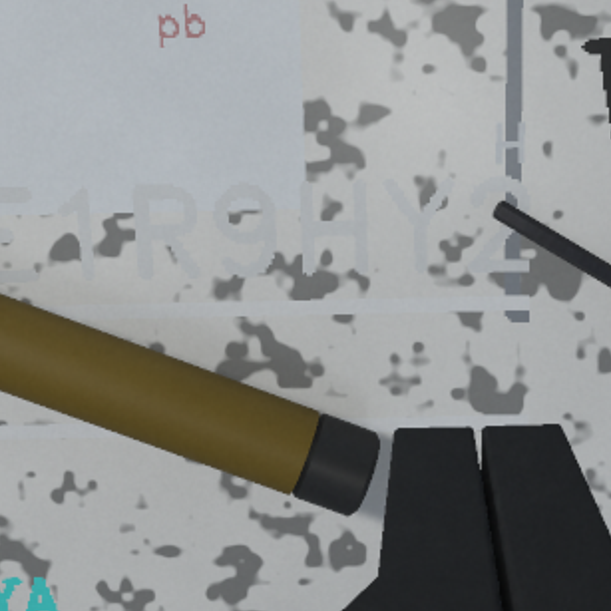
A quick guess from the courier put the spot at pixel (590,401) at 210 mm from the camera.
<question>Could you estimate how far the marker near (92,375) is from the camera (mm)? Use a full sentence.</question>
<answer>Along the camera's viewing axis, the marker near (92,375) is 153 mm out.</answer>
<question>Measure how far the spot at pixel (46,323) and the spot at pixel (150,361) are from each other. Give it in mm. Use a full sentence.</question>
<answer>Going straight from the spot at pixel (46,323) to the spot at pixel (150,361) covers 19 mm.</answer>
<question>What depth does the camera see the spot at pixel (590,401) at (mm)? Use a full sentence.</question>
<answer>The spot at pixel (590,401) sits 164 mm from the camera.</answer>
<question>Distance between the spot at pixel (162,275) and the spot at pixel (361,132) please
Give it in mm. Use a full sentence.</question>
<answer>Measured in 3D, the distance from the spot at pixel (162,275) to the spot at pixel (361,132) is 46 mm.</answer>
